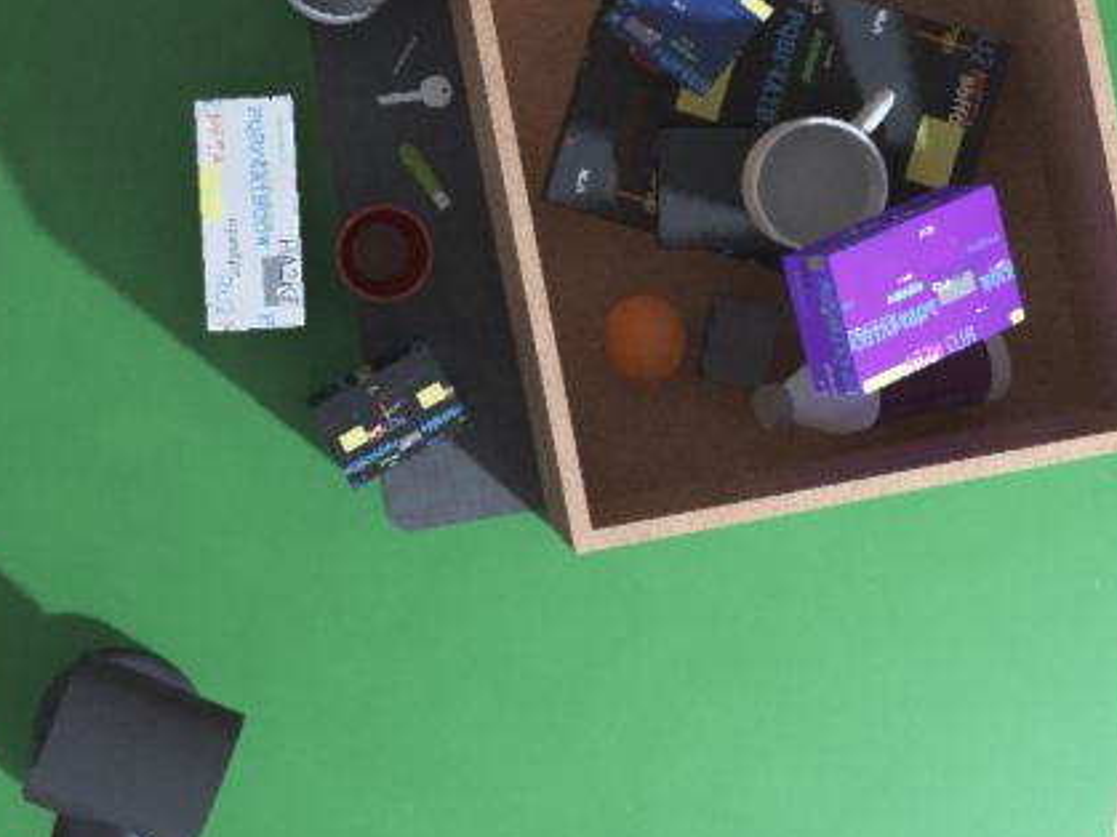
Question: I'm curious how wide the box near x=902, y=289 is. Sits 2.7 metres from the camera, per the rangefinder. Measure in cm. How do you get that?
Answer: Depth = 270.0 cm (as stated)
Edge pixels: (873, 216), (935, 358)
Apparent size = √((935 - 873)² + (358 - 216)²) = 155 px
Focal length ≈ 4130 px
Physical size = depth × apparent size / focal length = 270.0 × 155 / 4130 = 10.1 cm
